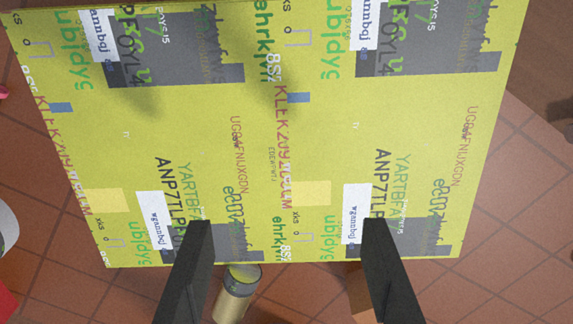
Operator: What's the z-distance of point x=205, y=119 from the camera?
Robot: about 194mm
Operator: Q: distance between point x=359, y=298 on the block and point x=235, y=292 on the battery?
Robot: about 88mm
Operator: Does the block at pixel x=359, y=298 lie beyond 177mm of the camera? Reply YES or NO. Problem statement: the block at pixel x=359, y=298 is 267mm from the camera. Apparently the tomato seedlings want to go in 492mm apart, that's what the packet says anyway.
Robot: YES
